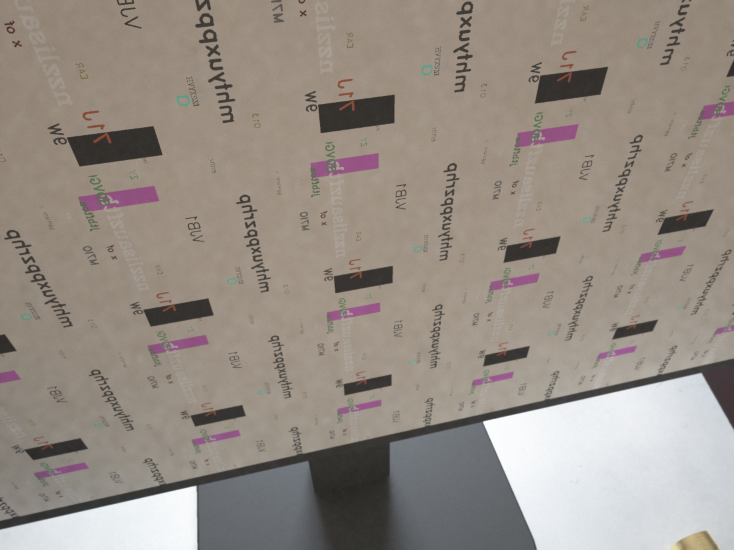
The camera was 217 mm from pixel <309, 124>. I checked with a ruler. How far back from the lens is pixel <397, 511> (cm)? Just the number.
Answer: 43.7
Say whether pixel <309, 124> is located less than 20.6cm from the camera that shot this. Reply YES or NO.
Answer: NO
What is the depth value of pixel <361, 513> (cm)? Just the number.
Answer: 43.6
